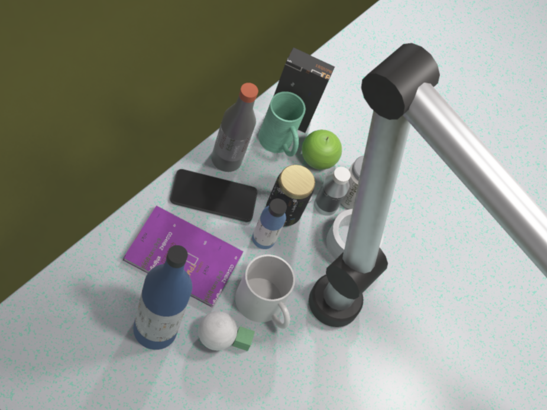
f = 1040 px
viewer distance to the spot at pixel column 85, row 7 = 10.5 ft
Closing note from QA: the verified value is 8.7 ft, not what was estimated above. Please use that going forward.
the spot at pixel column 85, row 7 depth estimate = 8.7 ft
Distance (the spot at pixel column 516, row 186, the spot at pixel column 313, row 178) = 1.5 ft
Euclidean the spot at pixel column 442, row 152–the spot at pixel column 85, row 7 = 5.6 ft
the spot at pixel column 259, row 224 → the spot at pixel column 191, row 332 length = 0.6 ft
